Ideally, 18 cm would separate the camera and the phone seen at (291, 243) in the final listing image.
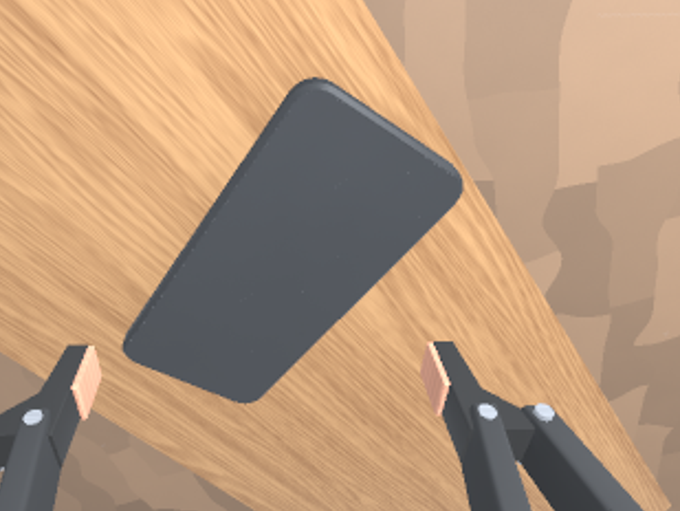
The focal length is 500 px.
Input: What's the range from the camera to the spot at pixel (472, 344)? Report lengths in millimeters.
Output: approximately 234 mm
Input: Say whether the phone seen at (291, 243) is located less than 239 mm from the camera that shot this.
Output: yes
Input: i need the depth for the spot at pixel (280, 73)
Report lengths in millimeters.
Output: approximately 150 mm
